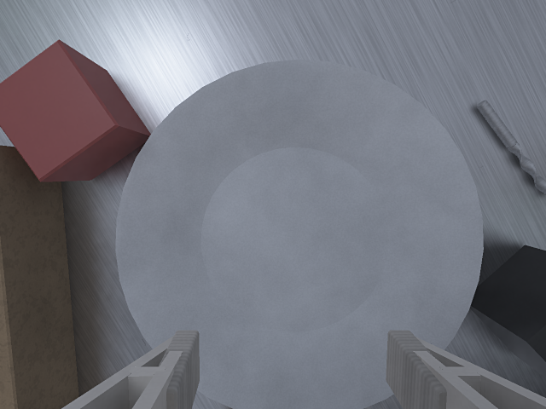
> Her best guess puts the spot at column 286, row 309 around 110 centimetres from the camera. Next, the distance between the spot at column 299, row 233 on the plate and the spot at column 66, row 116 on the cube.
Taking depth into account, the spot at column 299, row 233 on the plate and the spot at column 66, row 116 on the cube are 12.3 centimetres apart.
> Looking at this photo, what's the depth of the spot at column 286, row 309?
The z-distance from the camera to the spot at column 286, row 309 is 18.2 centimetres.
